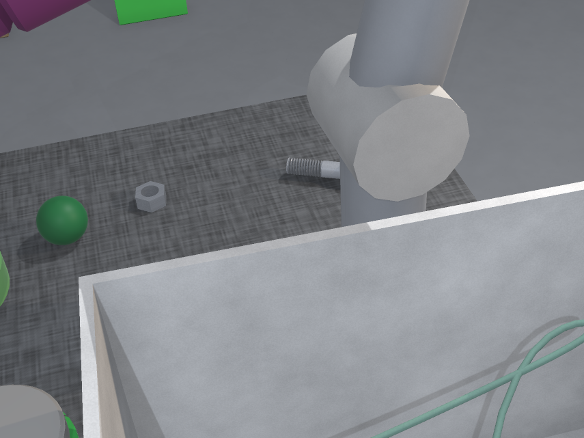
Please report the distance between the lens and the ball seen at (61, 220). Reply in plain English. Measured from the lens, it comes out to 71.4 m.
That 71.4 m doesn't fit this picture. I'd estimate 71.4 cm.
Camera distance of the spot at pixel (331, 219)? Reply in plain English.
Depth: 74.9 cm.
